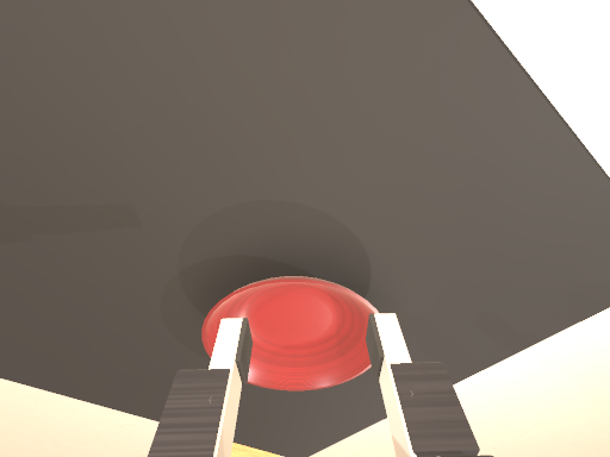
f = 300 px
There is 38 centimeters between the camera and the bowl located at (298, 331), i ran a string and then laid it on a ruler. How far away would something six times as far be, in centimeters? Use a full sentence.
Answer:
Going by the figure you gave, it's 228 centimeters.
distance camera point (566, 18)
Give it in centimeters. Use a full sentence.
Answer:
Seen from the camera, point (566, 18) lies at a depth of 83 centimeters.
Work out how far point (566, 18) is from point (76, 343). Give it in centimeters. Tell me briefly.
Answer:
Straight-line distance, point (566, 18) to point (76, 343): 136 centimeters.
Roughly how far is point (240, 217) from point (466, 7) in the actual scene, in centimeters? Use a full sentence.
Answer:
Going straight from point (240, 217) to point (466, 7) covers 23 centimeters.
